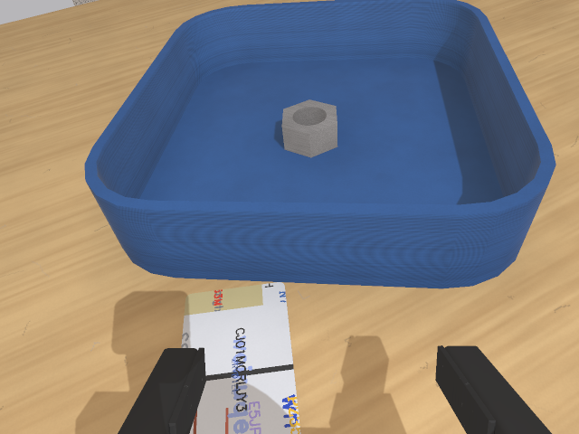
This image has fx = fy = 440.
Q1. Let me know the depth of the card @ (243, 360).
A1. 8.2 in

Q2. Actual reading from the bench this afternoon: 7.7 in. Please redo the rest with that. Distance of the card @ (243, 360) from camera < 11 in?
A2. yep

